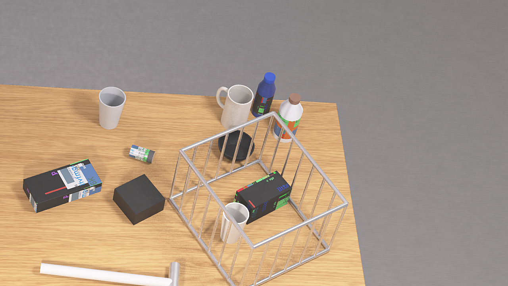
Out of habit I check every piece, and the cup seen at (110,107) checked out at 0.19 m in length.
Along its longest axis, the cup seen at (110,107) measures 0.19 m.
